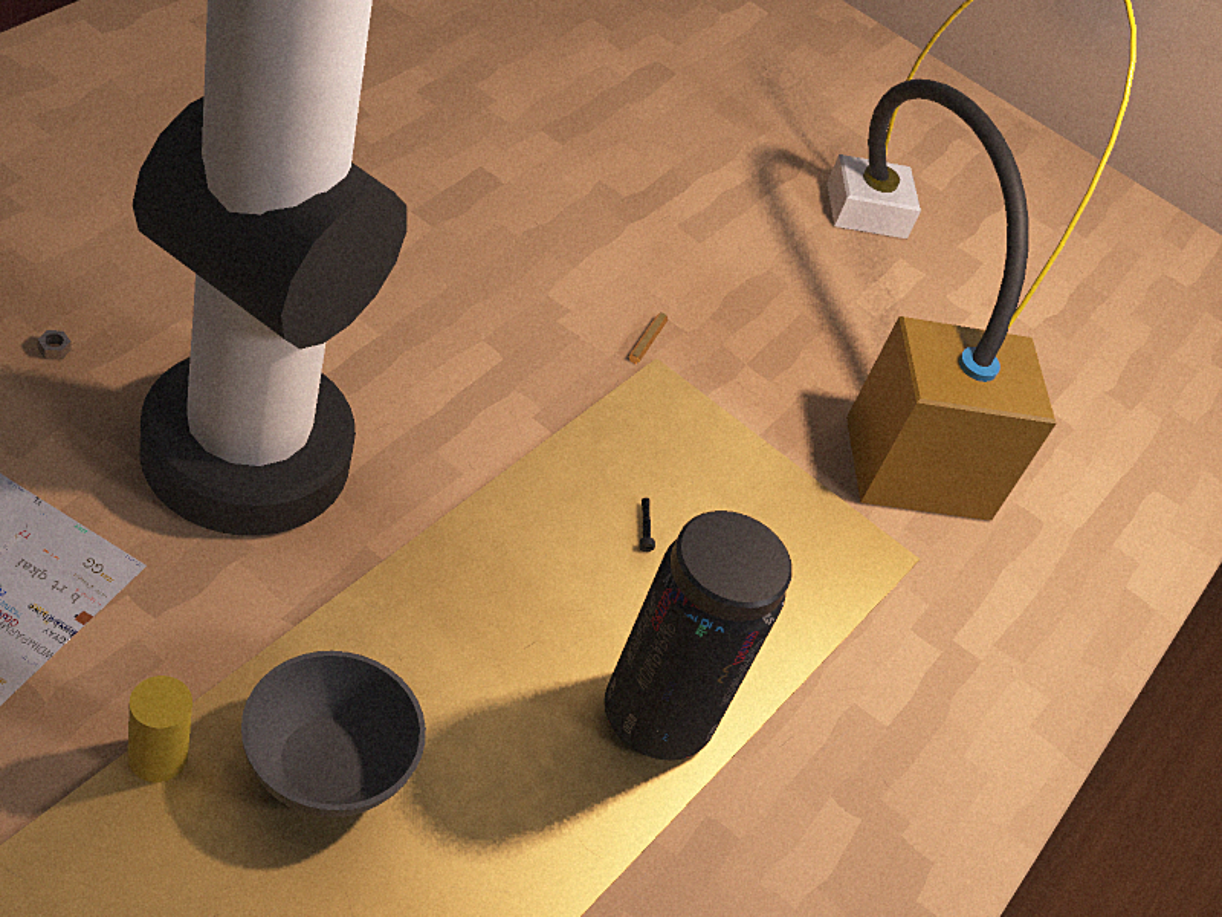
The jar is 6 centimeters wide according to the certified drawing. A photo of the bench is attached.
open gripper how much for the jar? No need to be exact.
6 centimeters.
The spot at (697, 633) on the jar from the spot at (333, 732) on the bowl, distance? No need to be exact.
About 19 centimeters.
